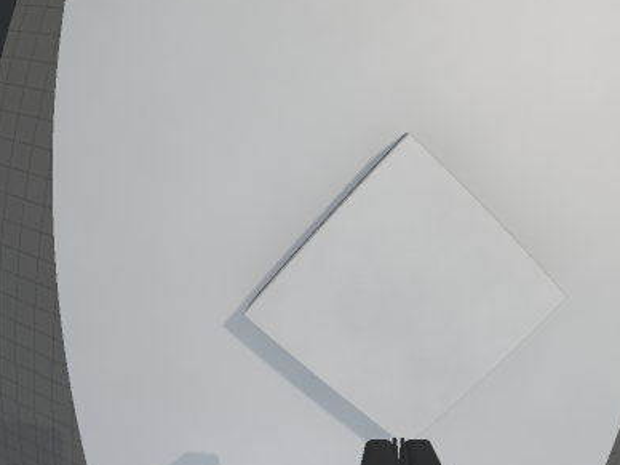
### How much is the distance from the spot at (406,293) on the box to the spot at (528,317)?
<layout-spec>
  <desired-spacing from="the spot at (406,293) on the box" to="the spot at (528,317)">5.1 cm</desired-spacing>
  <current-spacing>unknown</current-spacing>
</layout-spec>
6 cm

